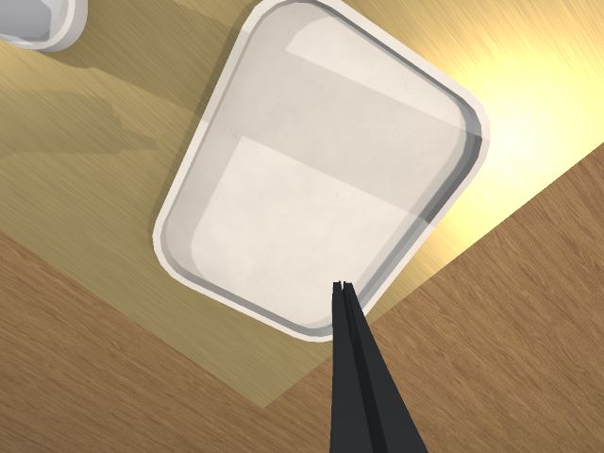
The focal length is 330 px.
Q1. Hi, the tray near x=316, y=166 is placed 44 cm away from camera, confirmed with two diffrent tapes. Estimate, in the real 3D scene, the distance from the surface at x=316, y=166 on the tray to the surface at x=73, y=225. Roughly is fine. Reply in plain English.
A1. Straight line: 36 cm.

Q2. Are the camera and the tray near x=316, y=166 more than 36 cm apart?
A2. yes

